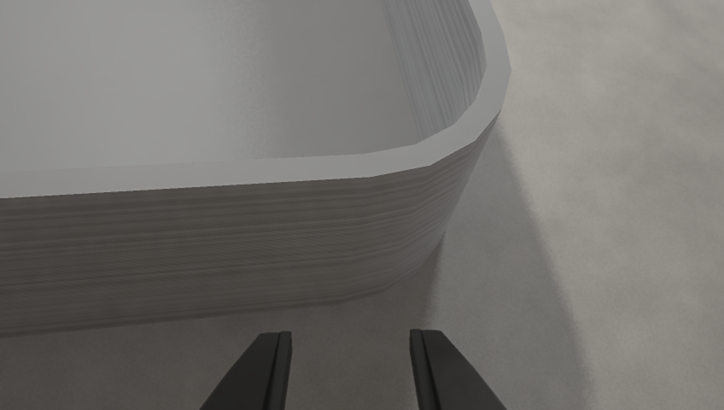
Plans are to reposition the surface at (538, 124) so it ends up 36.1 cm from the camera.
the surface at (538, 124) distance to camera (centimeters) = 27.2
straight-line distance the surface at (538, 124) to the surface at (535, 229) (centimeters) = 5.6
